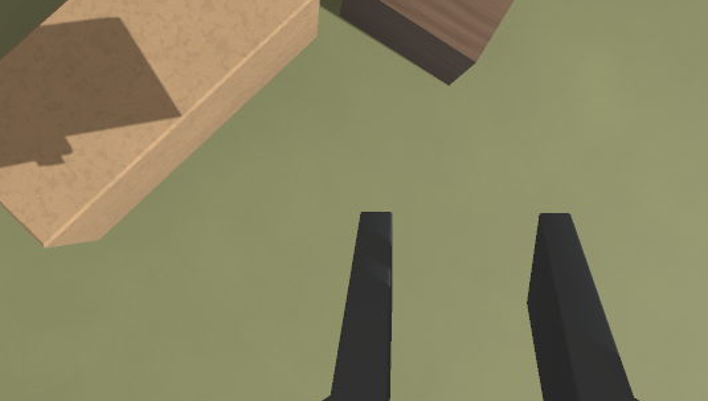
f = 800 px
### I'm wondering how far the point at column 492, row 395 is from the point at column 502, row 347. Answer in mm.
16 millimeters

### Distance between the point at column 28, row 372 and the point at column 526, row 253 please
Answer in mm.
163 millimeters

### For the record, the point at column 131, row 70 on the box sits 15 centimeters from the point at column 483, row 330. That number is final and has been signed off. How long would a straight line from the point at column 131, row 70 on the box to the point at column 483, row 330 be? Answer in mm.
150 millimeters

